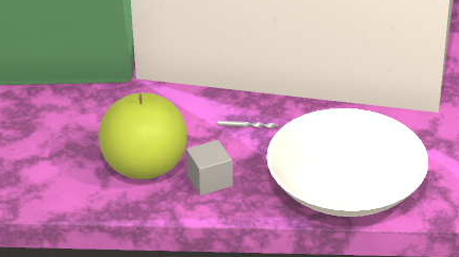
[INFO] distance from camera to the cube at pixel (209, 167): 116.2 centimetres.
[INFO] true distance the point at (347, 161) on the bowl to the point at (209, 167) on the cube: 13.3 centimetres.
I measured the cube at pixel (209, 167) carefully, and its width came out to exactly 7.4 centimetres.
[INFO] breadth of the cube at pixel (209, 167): 7.4 centimetres.
